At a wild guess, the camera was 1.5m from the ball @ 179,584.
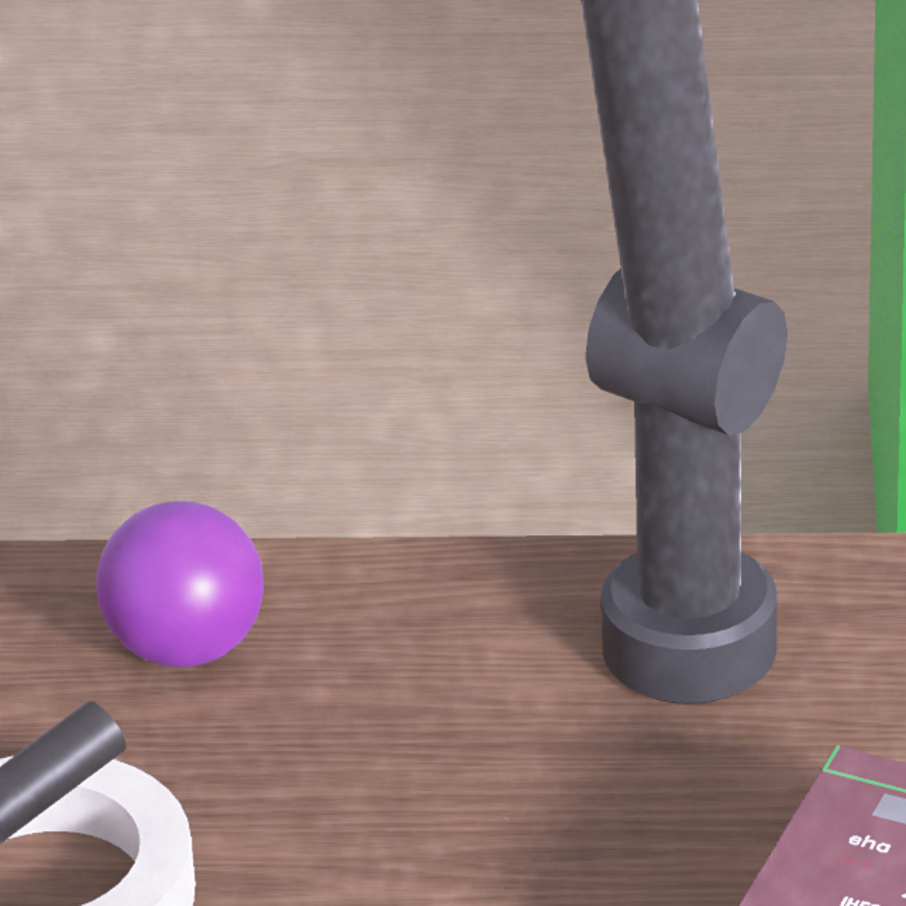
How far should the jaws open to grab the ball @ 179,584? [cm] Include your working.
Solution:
Distance ≈ 184.4 cm
Edges: (96, 583), (262, 583)
Size in the image = 262 - 96 = 166 px
Focal length ≈ 4640 px
Actual size = distance · size in the image / focal length = 184.4 · 166 / 4640 = 6.6 cm
